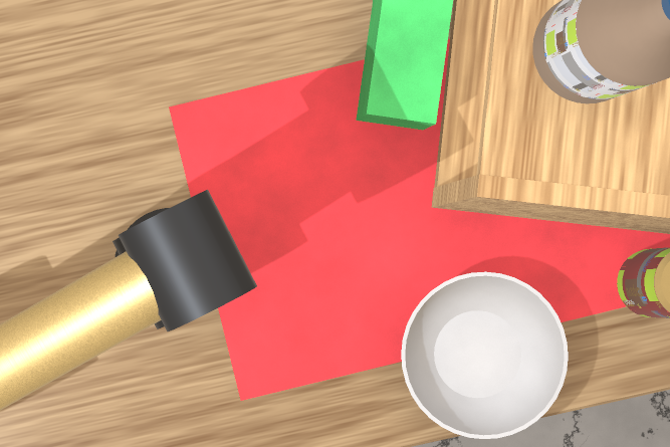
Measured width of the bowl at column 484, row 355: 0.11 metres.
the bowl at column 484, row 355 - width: 0.11 metres
